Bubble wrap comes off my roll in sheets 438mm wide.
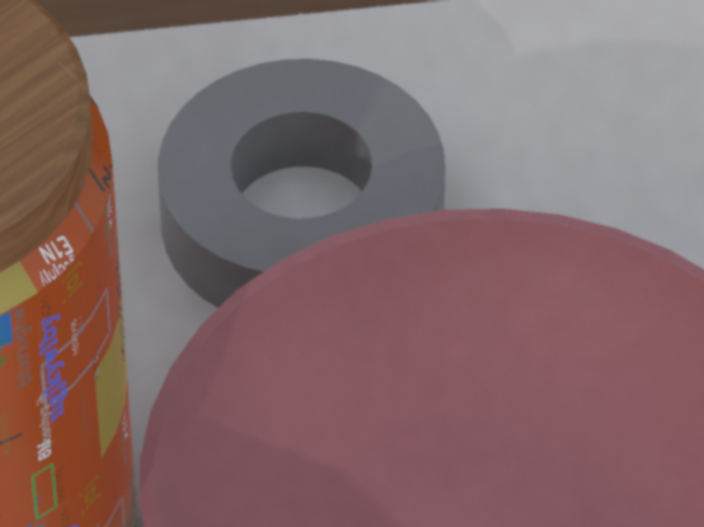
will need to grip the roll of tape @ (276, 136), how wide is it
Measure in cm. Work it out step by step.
Distance ≈ 100.4 cm
Edges: (161, 218), (419, 105)
Size in pixels = √((419 − 161)² + (218 − 105)²) = 282 px
Focal length ≈ 4430 px
Actual size = distance × size in pixels ÷ focal length = 100.4 × 282 ÷ 4430 = 6.4 cm
